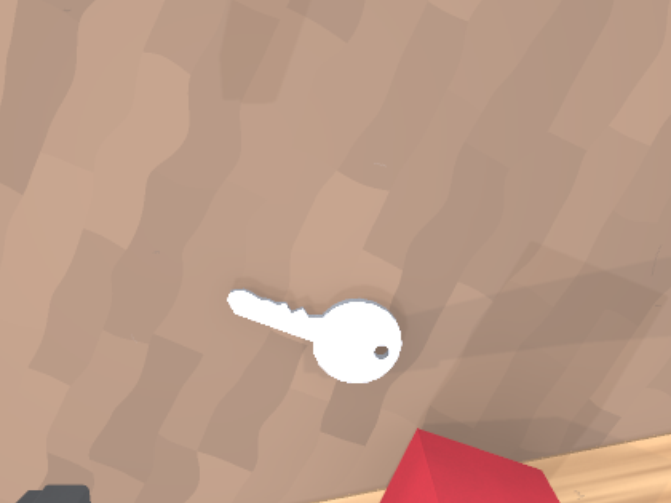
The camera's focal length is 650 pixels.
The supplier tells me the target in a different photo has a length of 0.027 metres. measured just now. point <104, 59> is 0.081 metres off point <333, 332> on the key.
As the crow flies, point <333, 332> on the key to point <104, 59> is 0.081 metres.
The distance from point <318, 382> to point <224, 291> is 0.035 metres.
